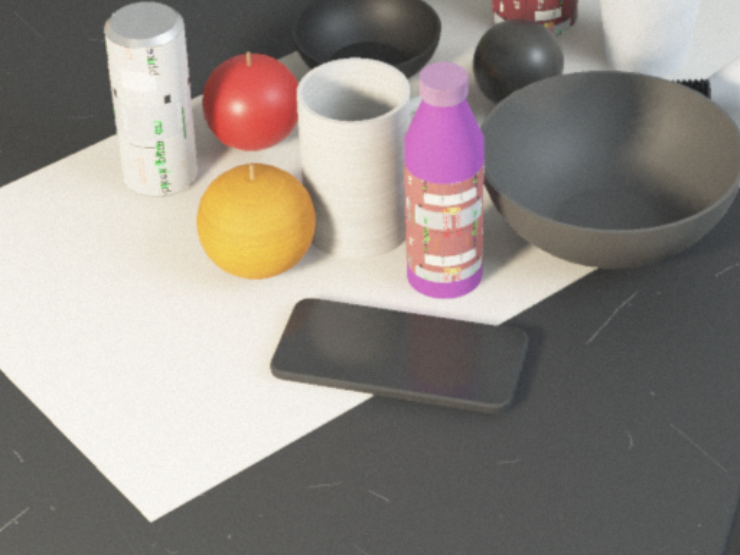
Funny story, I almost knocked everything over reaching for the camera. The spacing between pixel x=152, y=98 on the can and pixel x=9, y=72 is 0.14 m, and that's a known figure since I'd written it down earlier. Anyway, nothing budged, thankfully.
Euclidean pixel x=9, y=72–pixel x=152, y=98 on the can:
0.14 m
